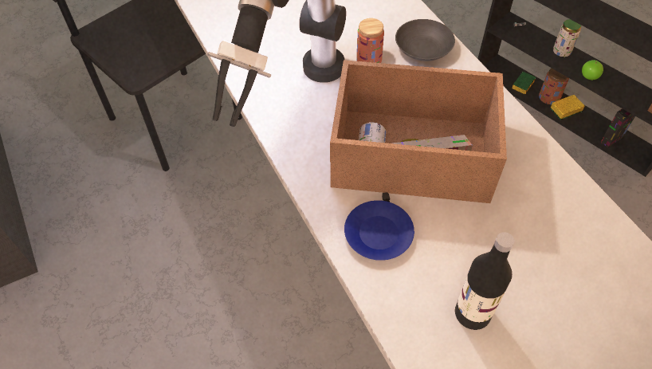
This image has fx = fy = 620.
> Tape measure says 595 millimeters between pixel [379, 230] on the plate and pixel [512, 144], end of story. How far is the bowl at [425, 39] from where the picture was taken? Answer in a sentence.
The camera depth at the bowl at [425, 39] is 2443 millimeters.
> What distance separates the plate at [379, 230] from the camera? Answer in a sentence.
The plate at [379, 230] has a depth from the camera of 1931 millimeters.
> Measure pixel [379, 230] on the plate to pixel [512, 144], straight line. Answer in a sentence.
The segment joining pixel [379, 230] on the plate and pixel [512, 144] has a length of 595 millimeters.
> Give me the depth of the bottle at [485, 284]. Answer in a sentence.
The camera is separated from the bottle at [485, 284] by 1534 millimeters.
